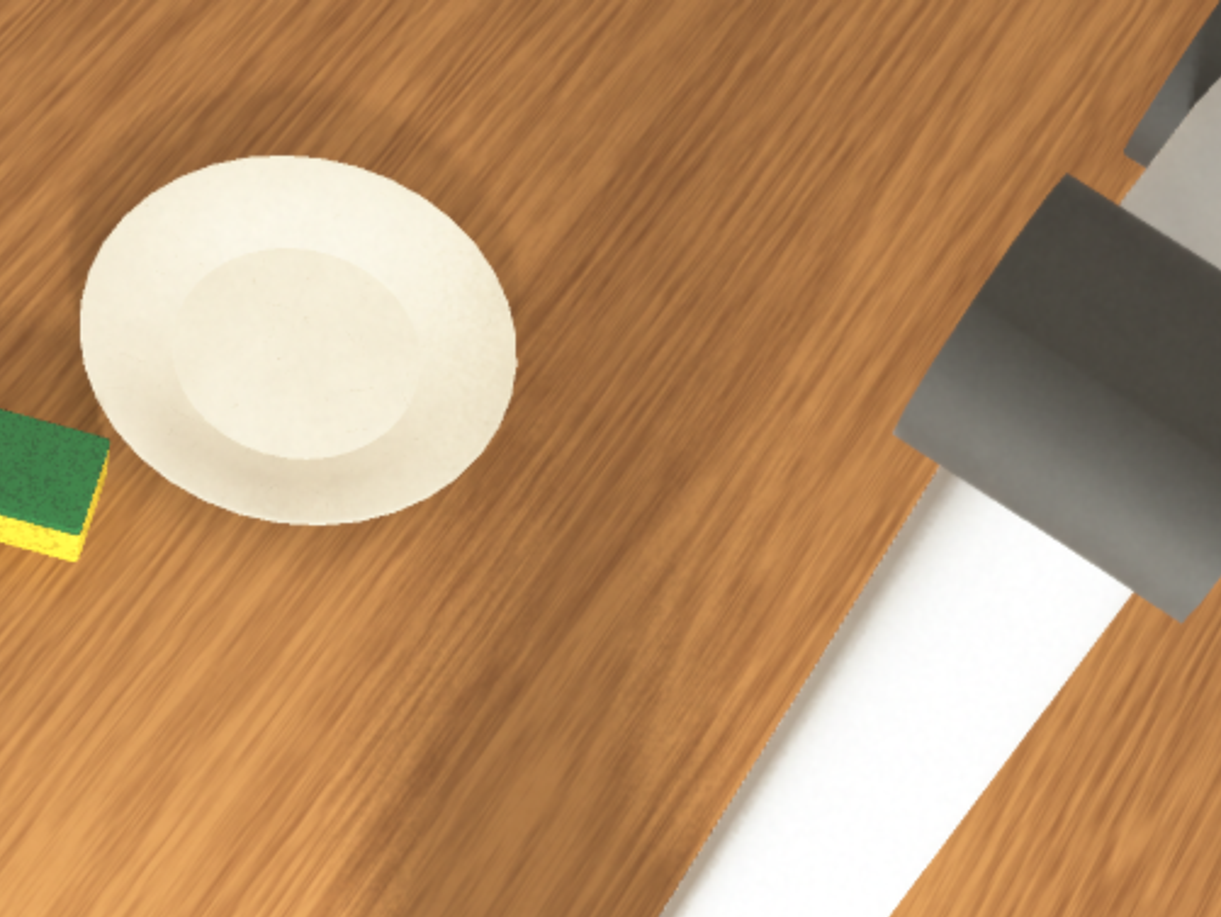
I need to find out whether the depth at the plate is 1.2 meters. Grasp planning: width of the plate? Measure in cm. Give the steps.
Depth ≈ 160.1 cm
Edges: (81, 340), (514, 340)
Size in pixels = 514 - 81 = 433 px
Focal length ≈ 2880 px
Real size = depth * size in pixels / focal length = 160.1 * 433 / 2880 = 24.1 cm
